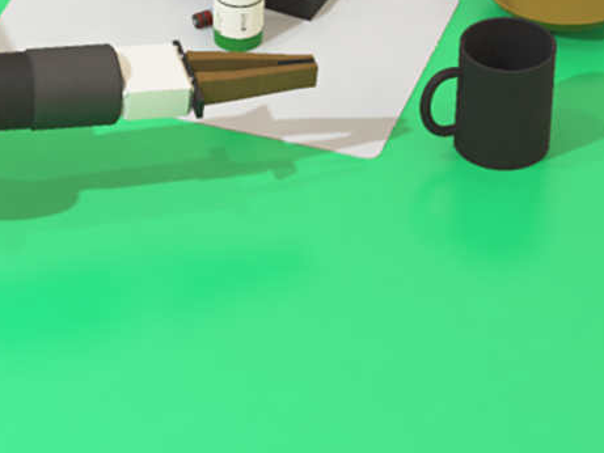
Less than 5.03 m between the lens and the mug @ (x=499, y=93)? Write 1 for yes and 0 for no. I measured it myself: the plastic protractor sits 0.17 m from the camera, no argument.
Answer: 1
